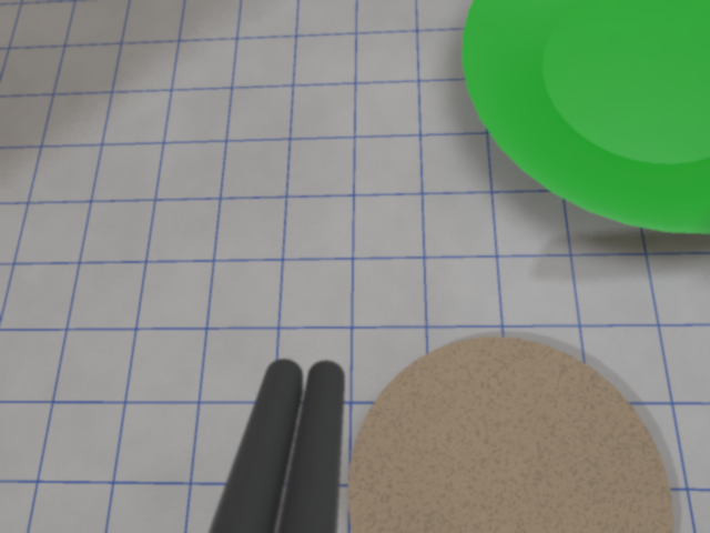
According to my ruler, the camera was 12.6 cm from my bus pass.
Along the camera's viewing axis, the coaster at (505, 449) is 19.1 cm out.
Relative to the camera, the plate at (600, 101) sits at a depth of 23.4 cm.
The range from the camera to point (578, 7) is 25.2 cm.
